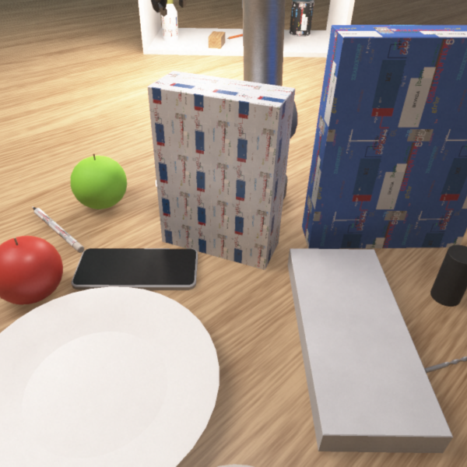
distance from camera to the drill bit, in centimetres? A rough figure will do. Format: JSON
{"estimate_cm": 45}
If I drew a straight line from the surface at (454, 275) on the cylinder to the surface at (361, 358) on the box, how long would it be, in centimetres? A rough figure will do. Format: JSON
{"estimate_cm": 16}
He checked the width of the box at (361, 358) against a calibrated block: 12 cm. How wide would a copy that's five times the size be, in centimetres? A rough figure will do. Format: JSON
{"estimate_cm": 60}
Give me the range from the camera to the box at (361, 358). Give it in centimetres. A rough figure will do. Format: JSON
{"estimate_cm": 46}
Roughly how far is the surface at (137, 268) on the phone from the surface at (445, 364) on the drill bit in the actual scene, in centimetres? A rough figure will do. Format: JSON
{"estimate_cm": 39}
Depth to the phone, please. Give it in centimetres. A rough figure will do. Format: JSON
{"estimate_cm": 60}
